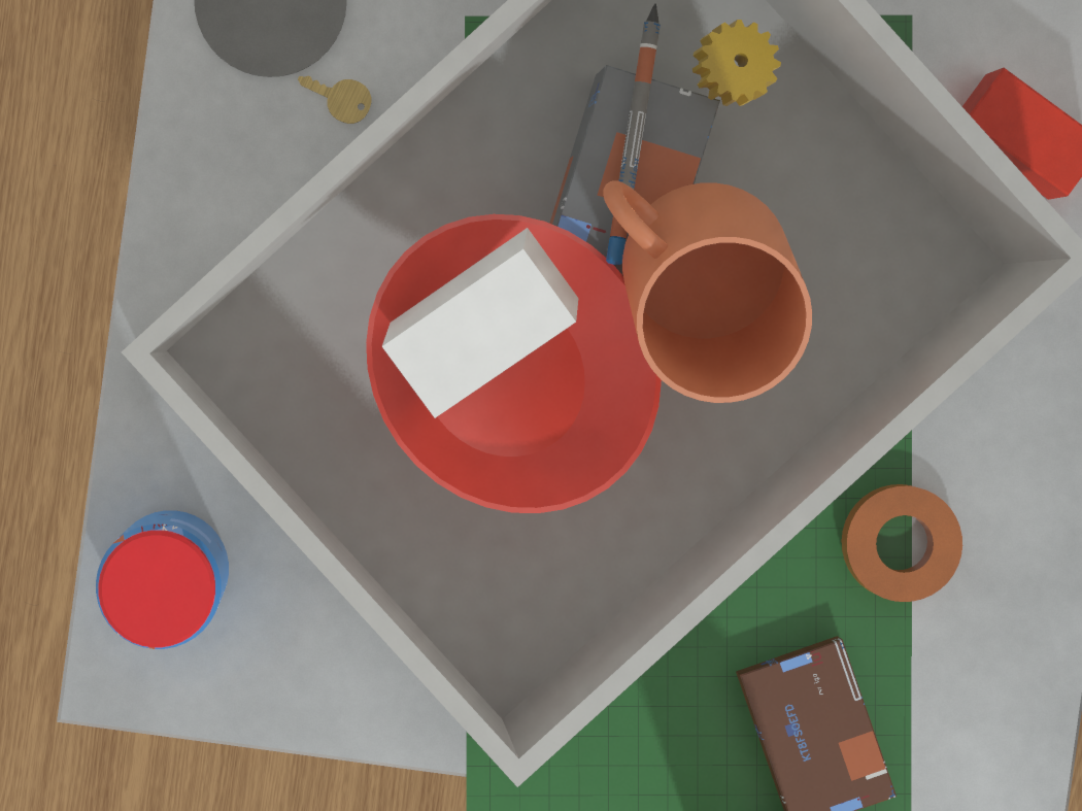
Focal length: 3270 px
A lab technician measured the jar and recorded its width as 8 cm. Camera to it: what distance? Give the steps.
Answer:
Real size = 8.0 cm (your figure)
Endpoints: (120, 536), (207, 623)
Apparent size = √((207 − 120)² + (623 − 536)²) = 123 px
Distance = focal length × real size ÷ apparent size = 3270 × 8.0 ÷ 123 = 212.7 cm
